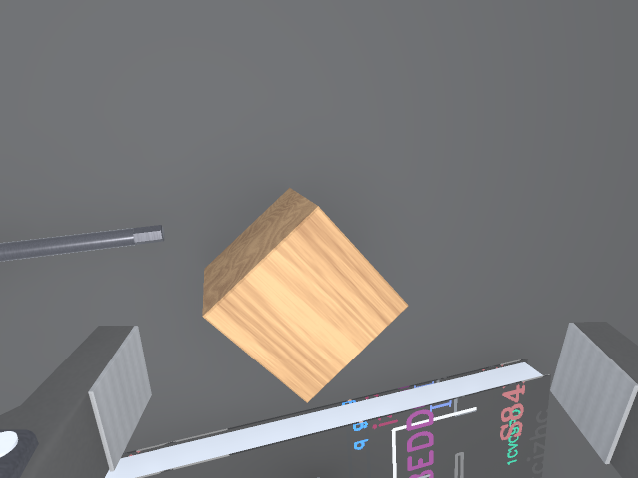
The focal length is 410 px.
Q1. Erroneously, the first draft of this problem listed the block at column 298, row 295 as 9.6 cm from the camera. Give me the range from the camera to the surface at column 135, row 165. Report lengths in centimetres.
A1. approx. 15 cm

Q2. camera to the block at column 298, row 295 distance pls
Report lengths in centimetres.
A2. approx. 12.7 cm

